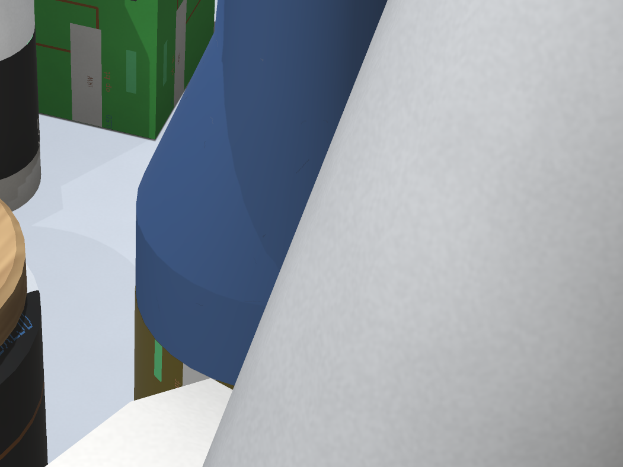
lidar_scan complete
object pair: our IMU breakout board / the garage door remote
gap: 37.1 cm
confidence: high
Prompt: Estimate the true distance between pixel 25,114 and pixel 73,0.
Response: 4.7 cm.

